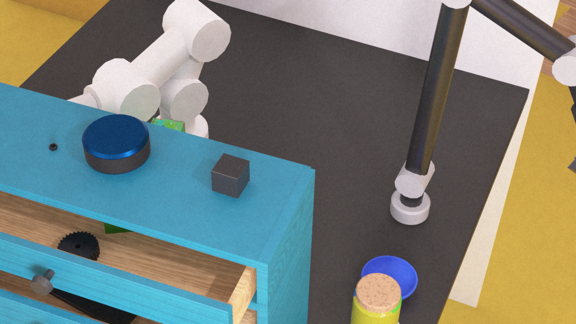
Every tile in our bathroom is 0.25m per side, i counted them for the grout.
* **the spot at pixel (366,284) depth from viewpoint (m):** 1.415
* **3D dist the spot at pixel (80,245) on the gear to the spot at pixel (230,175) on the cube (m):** 0.219
